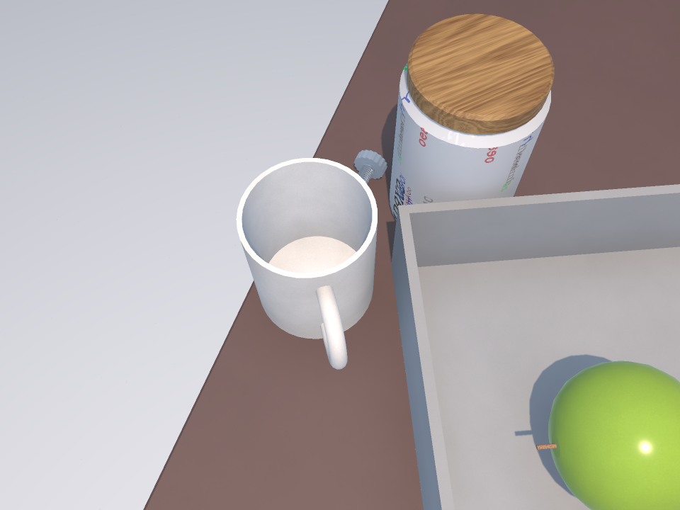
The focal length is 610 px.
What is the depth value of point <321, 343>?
400 mm
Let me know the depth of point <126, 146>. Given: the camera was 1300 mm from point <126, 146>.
1300 mm
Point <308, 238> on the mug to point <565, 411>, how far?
209 mm
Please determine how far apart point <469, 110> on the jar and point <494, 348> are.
165 mm
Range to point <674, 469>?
290 mm
